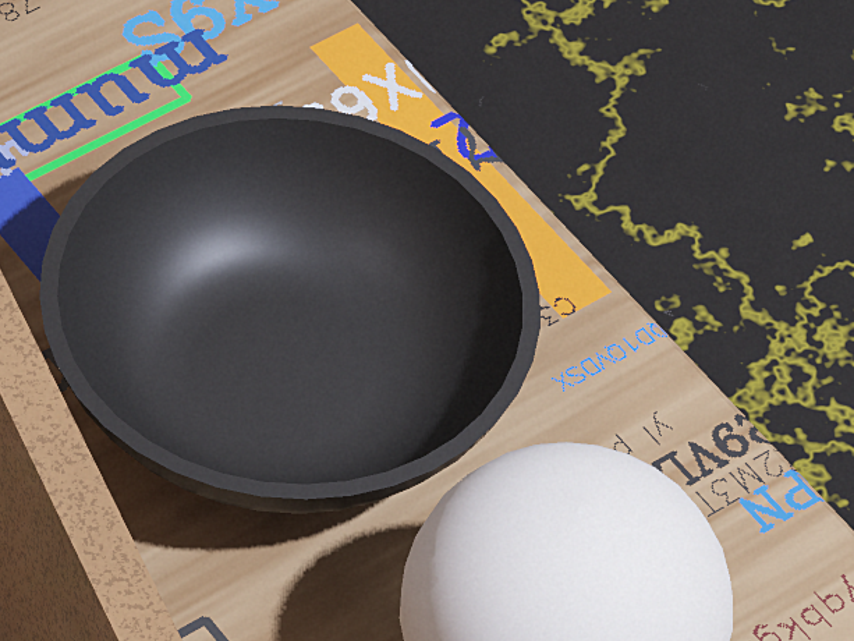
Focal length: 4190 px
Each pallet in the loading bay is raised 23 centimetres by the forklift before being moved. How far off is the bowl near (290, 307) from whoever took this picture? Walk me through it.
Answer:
True span ≈ 8.4 cm
Edge pixels: (41, 291), (540, 327)
Apparent span = sqrt((540 - 41)^2 + (327 - 291)^2) = 500 px
Distance = focal length * true span / apparent span = 4190 * 8.4 / 500 = 70.4 cm
